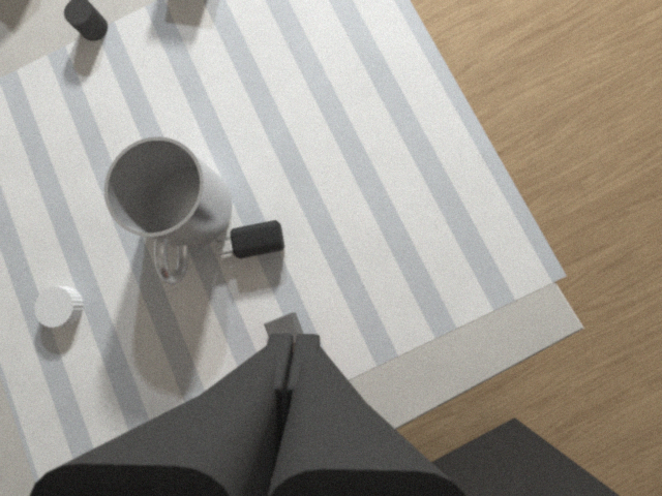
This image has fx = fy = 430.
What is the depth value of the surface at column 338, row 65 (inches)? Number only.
17
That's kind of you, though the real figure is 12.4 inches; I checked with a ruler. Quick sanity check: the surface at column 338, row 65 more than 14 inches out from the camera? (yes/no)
no
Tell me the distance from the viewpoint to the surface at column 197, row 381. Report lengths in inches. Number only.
11.5
